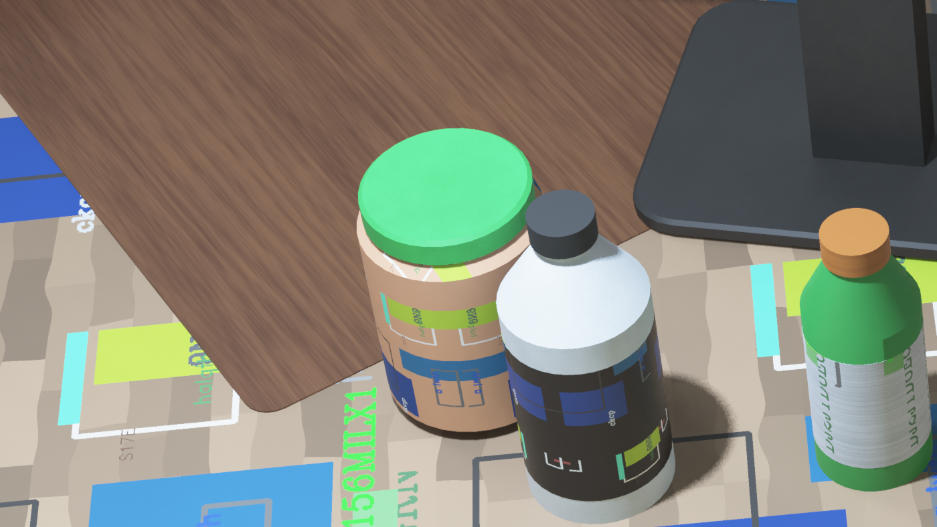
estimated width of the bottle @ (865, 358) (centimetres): 5
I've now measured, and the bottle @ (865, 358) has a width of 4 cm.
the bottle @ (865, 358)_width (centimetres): 4
